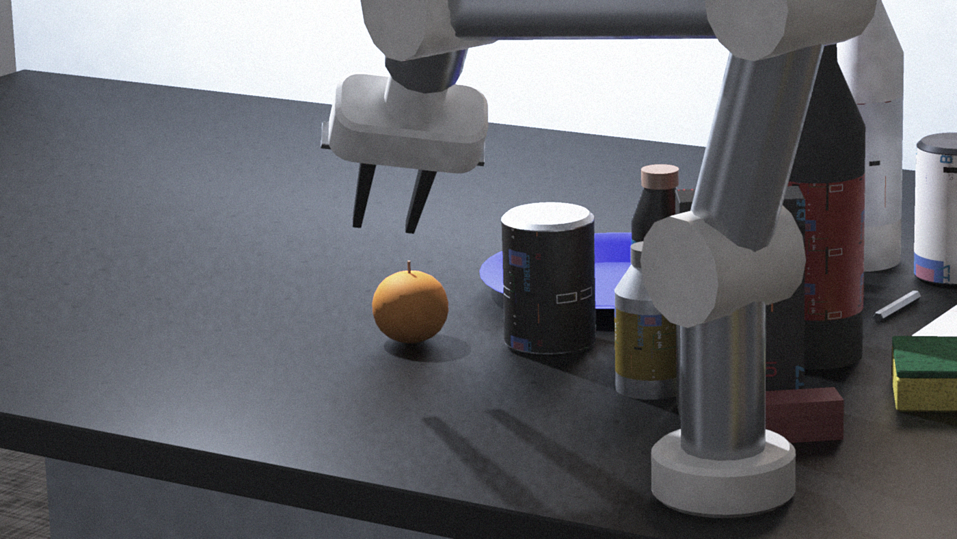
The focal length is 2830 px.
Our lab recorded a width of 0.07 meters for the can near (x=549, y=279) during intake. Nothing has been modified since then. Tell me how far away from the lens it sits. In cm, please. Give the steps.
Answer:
Physical size ≈ 7.0 cm (your figure)
Edges: (503, 280), (594, 279)
Size in the image = √((594 − 503)² + (280 − 279)²) = 91 px
Depth = focal length × physical size ÷ size in the image = 2830 × 7.0 ÷ 91 = 217.7 cm
